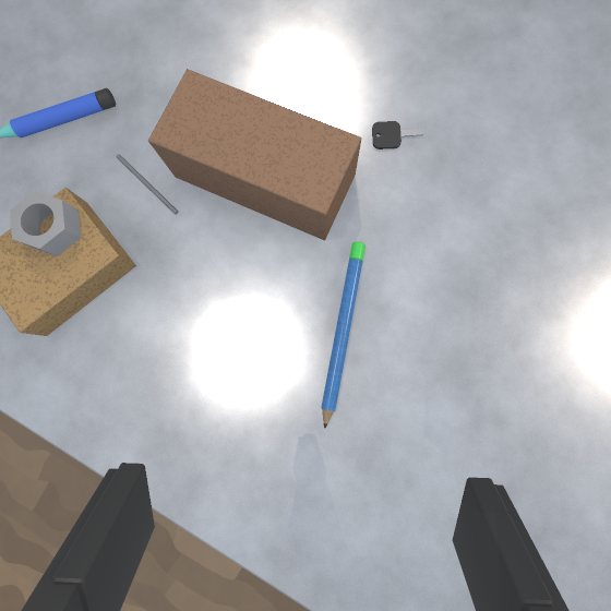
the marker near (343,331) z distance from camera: 31.7 cm.
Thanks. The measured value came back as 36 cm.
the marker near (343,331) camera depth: 36 cm.
